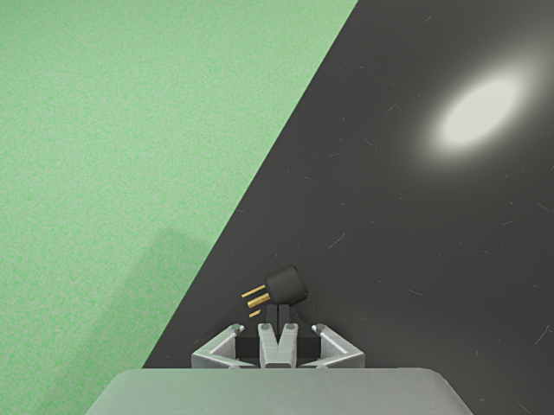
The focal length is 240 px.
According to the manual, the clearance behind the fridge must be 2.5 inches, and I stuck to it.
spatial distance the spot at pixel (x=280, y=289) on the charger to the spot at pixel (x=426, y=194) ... 5.9 inches.
